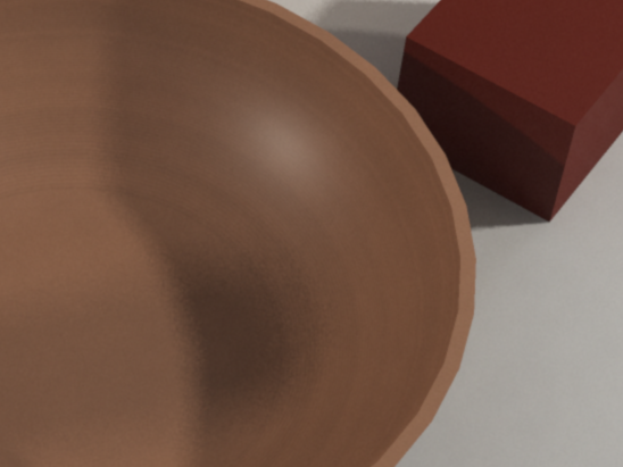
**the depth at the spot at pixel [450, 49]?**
48.1 centimetres from the camera.

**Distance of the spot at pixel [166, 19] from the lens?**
Its depth is about 48.1 centimetres.

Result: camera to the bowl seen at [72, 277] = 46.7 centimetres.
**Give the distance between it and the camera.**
According to the information above, 46.7 centimetres.

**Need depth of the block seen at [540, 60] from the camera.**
The camera is 48.1 centimetres from the block seen at [540, 60].

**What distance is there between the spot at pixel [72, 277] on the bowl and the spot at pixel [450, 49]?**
Straight line: 9.4 centimetres.

